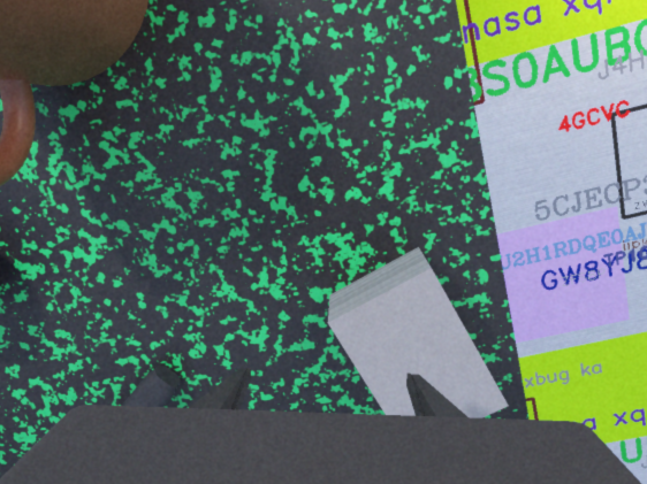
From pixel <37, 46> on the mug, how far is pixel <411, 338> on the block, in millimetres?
about 156 mm

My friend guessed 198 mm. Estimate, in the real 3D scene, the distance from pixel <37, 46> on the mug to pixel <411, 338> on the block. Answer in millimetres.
about 156 mm

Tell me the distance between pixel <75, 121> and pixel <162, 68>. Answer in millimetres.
about 43 mm

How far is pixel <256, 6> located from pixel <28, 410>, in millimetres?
about 213 mm

